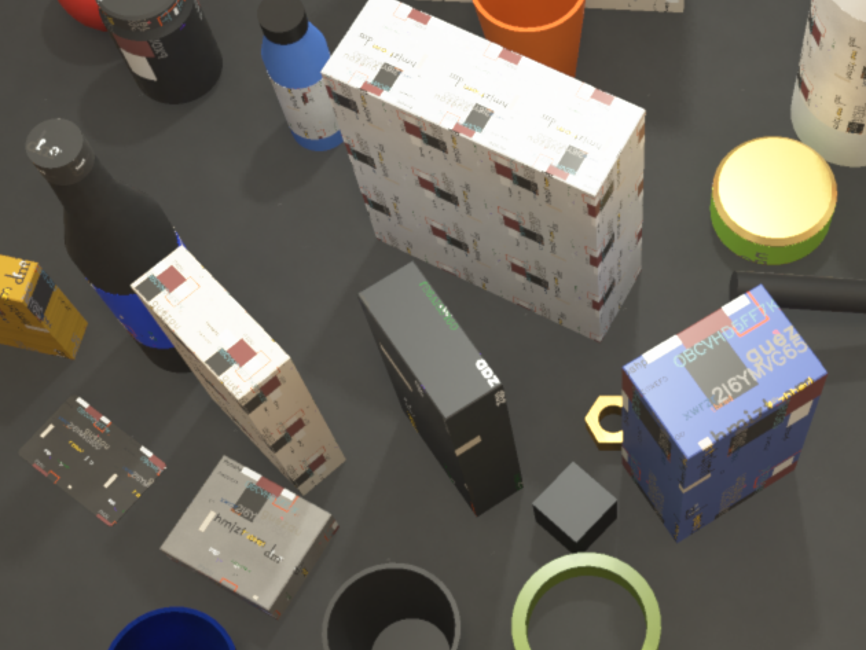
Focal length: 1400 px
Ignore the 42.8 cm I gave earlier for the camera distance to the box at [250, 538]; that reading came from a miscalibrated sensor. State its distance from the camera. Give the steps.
Physical span ≈ 8.8 cm
Endpoints: (191, 502), (310, 570)
Apparent span = √((310 - 191)² + (570 - 502)²) = 137 px
Distance from the camera = focal length × physical span / apparent span = 1400 × 8.8 / 137 = 89.9 cm
